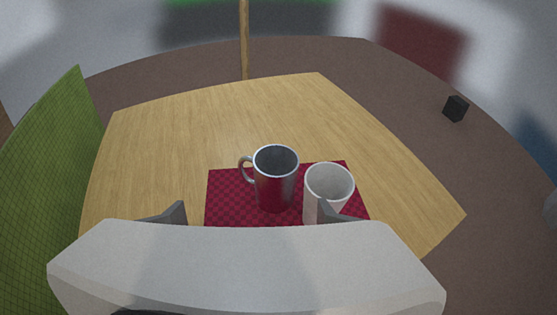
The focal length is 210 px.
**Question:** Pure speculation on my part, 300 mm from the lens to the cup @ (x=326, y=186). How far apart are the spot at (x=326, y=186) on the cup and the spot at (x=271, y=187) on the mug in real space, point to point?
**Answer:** Around 95 mm.

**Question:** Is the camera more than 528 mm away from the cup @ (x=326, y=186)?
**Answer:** No.

